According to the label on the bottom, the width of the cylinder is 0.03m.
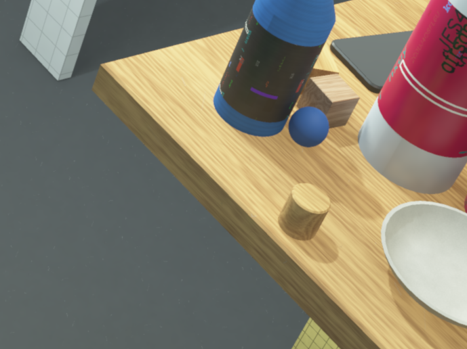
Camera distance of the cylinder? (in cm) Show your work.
Actual span = 3.0 cm (from the question)
Opposite edges: (285, 202), (322, 221)
Span in the image = sqrt((322 - 285)^2 + (221 - 202)^2) = 42 px
Focal length: about 1020 px
Depth = focal length * actual span / span in the image = 1020 * 3.0 / 42 = 72.9 cm
